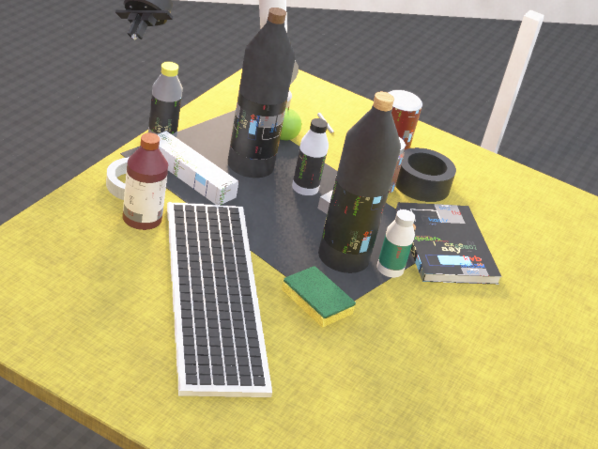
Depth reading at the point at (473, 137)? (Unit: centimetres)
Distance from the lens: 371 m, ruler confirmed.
It looks closer to 371 cm, so I'd double-check that 371 m.
